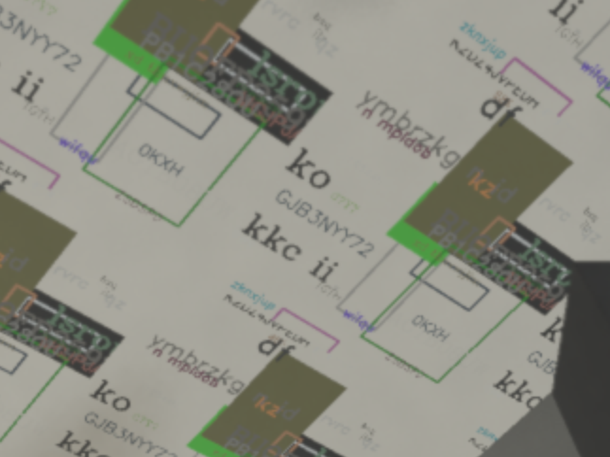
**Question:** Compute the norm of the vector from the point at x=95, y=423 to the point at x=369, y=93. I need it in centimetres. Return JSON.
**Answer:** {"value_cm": 9}

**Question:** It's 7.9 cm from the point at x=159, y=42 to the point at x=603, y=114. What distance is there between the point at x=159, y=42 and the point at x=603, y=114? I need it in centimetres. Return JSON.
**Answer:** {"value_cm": 7.9}

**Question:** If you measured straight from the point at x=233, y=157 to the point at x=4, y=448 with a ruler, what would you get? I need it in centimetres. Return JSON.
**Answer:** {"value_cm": 8.3}

